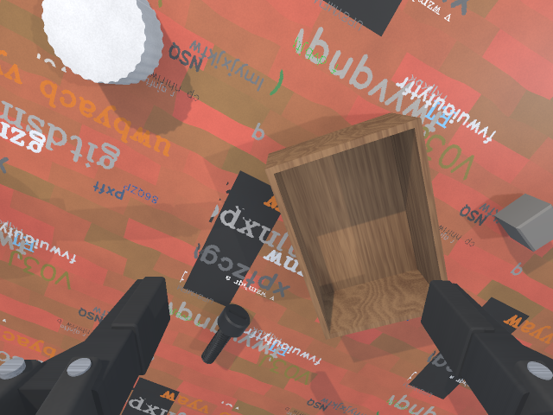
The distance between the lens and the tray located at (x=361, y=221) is 20.9 cm.
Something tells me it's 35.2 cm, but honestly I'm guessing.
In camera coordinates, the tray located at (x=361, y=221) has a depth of 20.9 cm.
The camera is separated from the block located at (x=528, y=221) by 18.5 cm.
